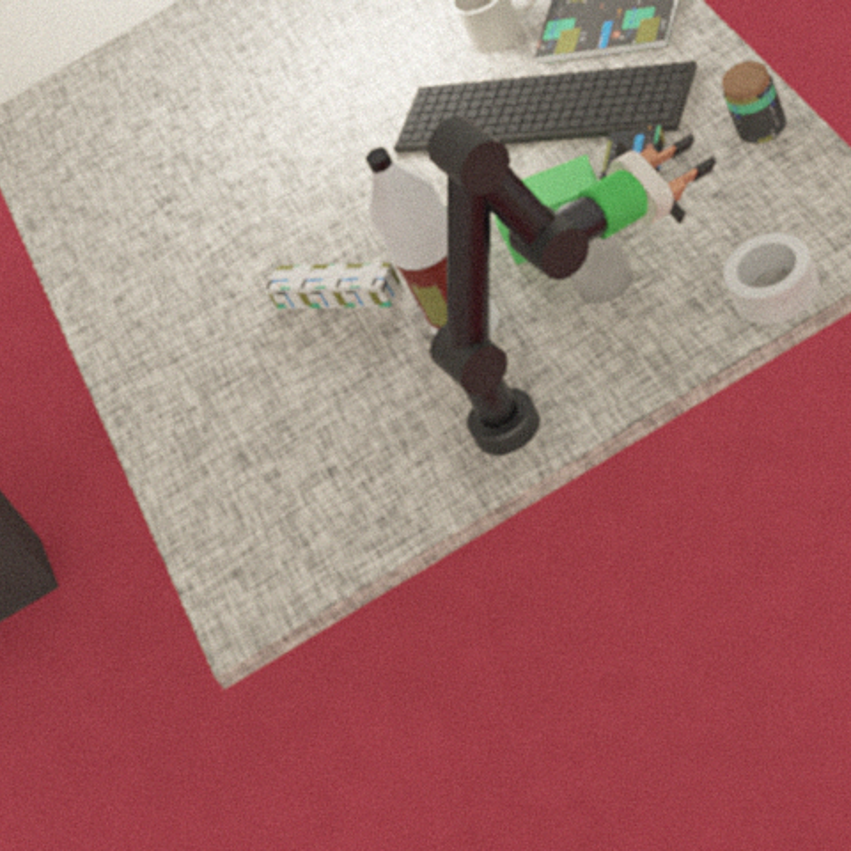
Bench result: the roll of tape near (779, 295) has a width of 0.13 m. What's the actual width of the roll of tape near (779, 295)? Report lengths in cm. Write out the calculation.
Physical size = 13.0 cm (from the question)
Answer: 13.0 cm
